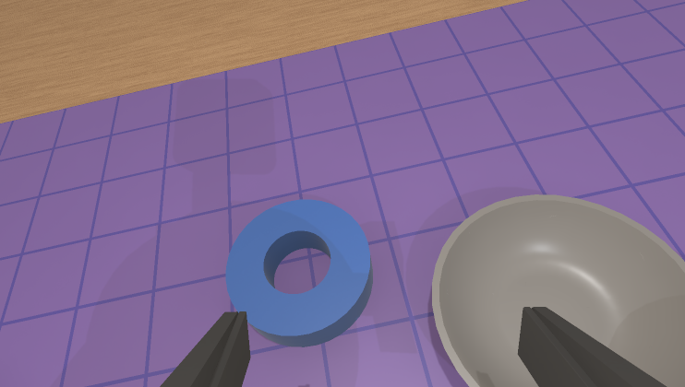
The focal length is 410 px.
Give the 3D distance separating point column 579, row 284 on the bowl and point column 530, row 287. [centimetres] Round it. 2 cm.
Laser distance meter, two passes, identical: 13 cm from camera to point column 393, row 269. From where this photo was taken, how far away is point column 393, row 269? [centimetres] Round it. 13 cm.
